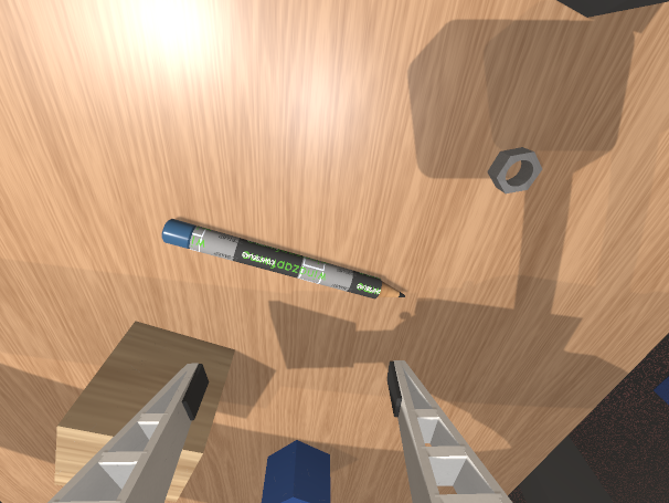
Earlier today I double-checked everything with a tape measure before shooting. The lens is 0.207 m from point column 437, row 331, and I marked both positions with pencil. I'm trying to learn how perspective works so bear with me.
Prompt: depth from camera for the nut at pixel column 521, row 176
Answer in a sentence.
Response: The nut at pixel column 521, row 176 has a depth from the camera of 0.146 m.

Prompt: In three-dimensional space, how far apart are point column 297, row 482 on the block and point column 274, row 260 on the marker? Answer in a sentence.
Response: The distance from point column 297, row 482 on the block to point column 274, row 260 on the marker is 0.215 m.

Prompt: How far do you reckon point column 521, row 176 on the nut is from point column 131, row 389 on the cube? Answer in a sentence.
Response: Between point column 521, row 176 on the nut and point column 131, row 389 on the cube, the distance is 0.233 m.

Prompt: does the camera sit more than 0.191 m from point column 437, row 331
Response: Yes

